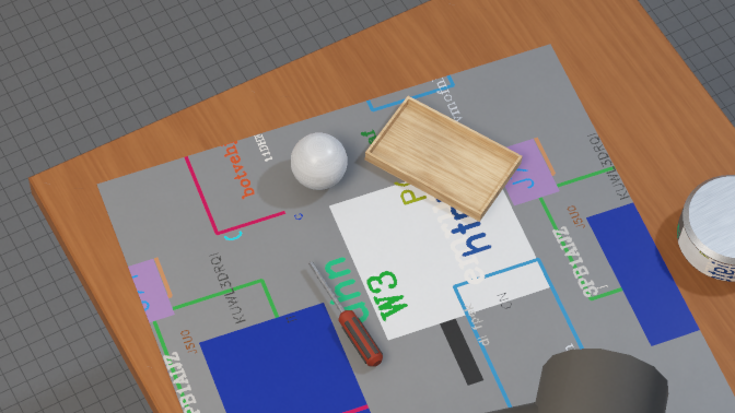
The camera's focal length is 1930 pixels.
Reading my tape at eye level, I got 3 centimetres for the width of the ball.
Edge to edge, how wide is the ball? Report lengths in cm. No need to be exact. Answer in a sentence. Width-wise, the ball comes in at 3 centimetres.
